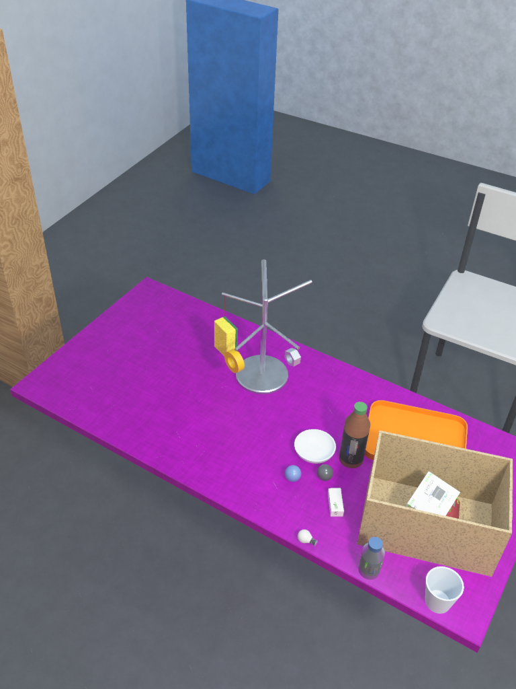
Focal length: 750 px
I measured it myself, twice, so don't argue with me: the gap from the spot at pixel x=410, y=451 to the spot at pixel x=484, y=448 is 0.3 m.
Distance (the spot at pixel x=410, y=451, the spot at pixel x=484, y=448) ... 0.3 m
